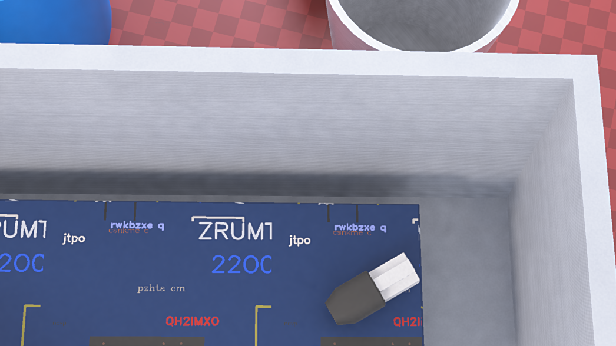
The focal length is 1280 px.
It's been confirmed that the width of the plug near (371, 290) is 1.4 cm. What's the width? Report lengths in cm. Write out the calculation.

Real span = 1.4 cm (as stated)
So the width is 1.4 cm.
